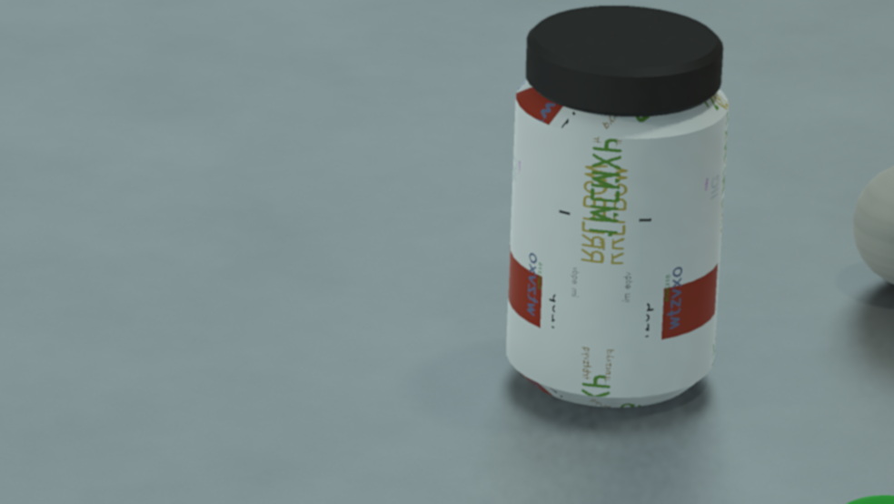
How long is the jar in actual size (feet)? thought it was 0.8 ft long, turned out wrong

0.4 ft

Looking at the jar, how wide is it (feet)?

0.2 ft

